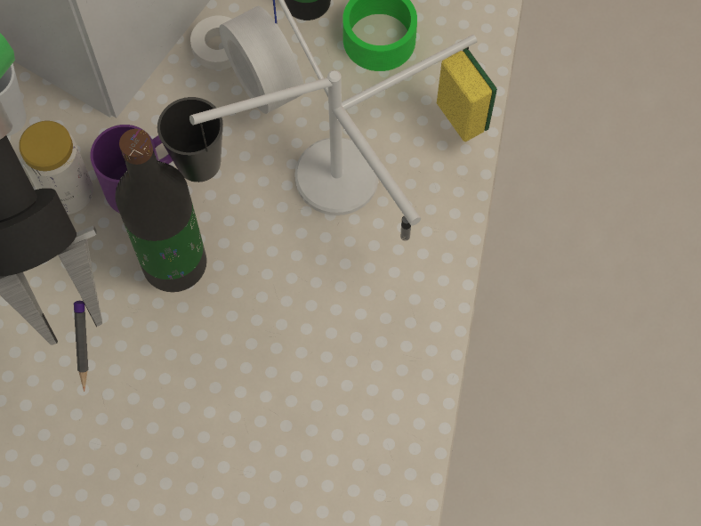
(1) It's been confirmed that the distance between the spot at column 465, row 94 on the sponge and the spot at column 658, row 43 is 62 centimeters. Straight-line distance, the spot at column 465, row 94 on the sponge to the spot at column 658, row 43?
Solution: 62 centimeters
